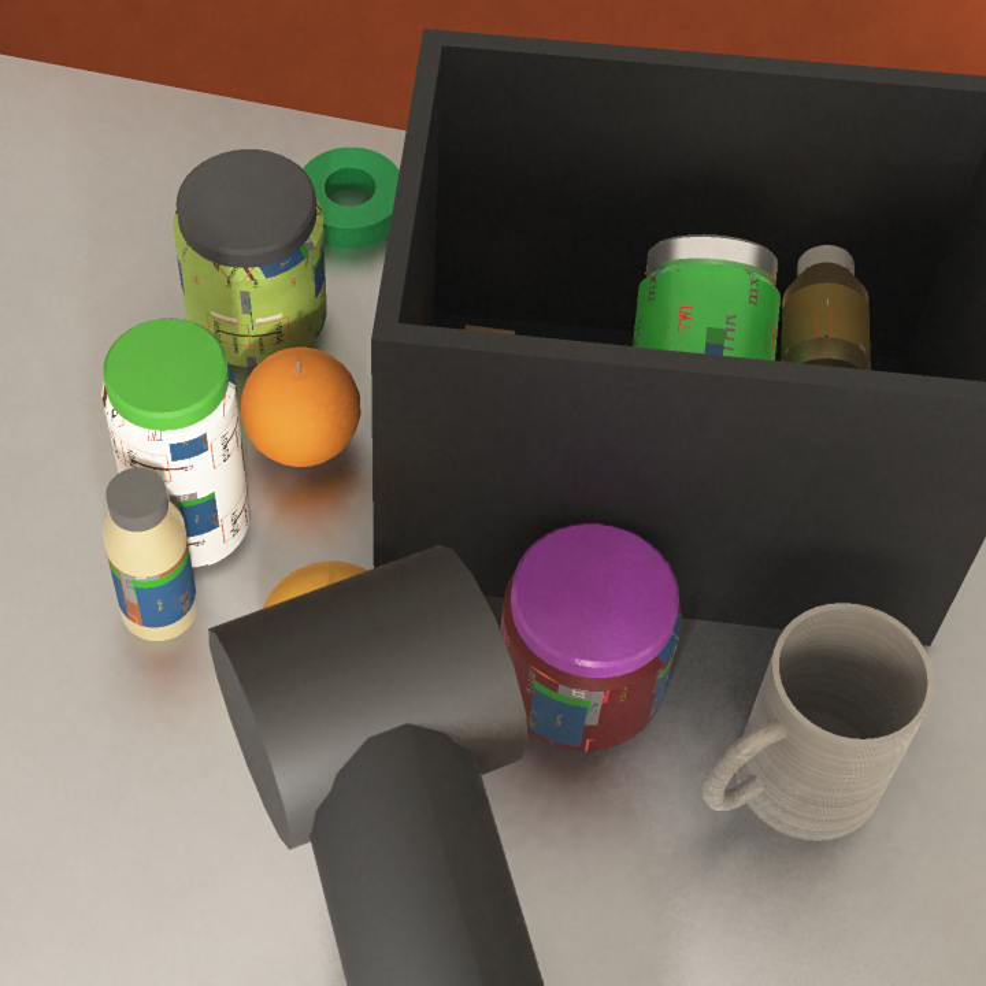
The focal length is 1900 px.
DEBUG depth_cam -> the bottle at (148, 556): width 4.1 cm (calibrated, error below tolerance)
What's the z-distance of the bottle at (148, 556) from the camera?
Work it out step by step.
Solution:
Actual size = 4.1 cm, as given
Endpoints: (110, 562), (188, 545)
Size in pixels = √((188 − 110)² + (562 − 545)²) = 80 px
Distance from the camera = focal length × actual size / size in pixels = 1900 × 4.1 / 80 = 97.4 cm
